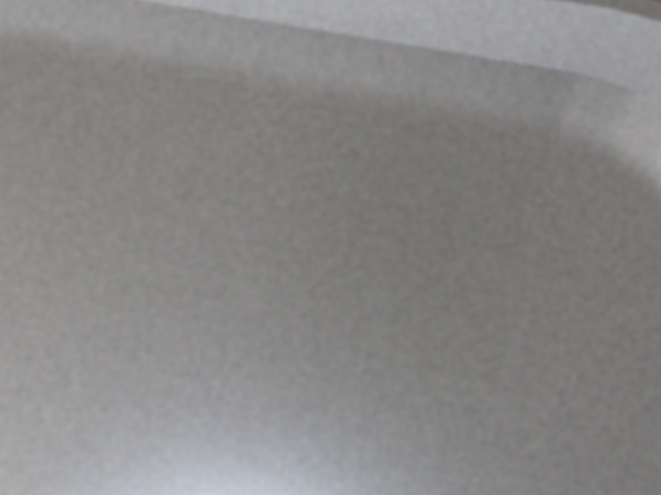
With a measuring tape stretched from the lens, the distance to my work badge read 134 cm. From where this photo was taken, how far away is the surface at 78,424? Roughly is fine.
Approximately 18 cm
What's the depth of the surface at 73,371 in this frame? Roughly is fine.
Approximately 18 cm
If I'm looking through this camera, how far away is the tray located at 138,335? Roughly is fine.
Approximately 18 cm
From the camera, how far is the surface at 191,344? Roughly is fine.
Approximately 18 cm
